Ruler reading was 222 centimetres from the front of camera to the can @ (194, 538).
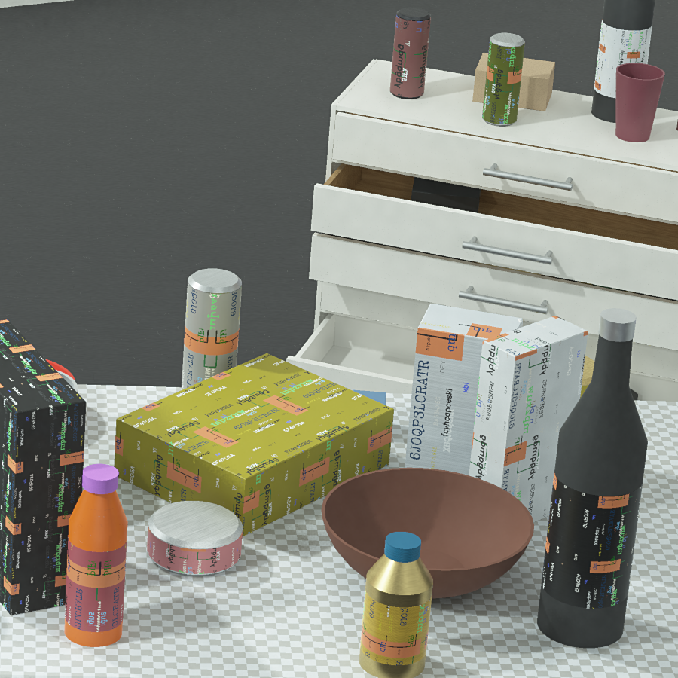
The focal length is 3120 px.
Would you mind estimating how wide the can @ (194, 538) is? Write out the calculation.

Distance ≈ 222.0 cm, as given
Opposite edges: (148, 538), (241, 538)
Apparent size = 241 − 148 = 93 px
True size = distance × apparent size / focal length = 222.0 × 93 / 3120 = 6.6 cm
